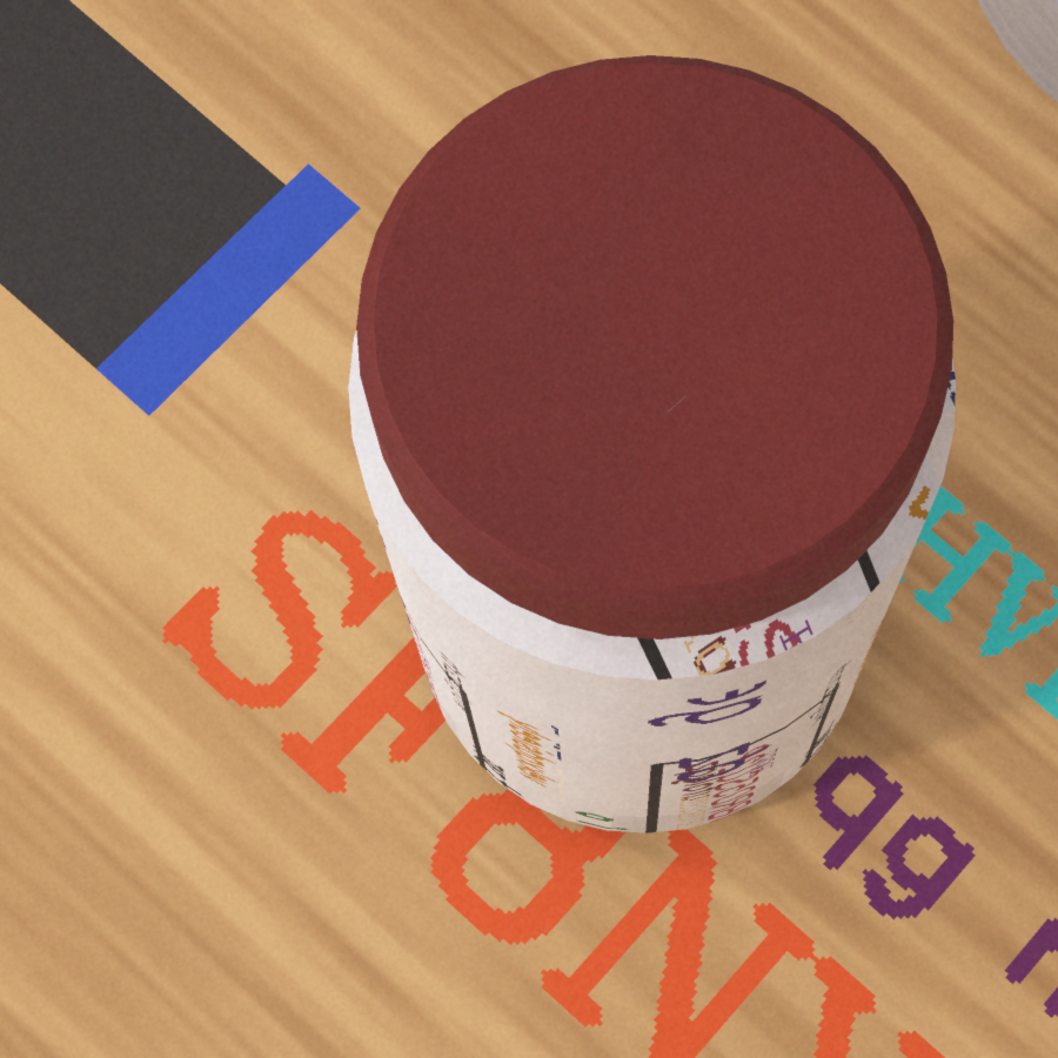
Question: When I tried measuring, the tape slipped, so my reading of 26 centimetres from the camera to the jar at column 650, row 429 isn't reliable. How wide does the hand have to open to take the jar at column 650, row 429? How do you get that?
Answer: Distance ~ 26.3 cm
Edge pixels: (358, 455), (952, 432)
Apparent size = sqrt((952 - 358)**2 + (455 - 432)**2) = 594 px
Focal length ~ 2370 px
Actual size = distance * apparent size / focal length = 26.3 * 594 / 2370 = 6.6 cm
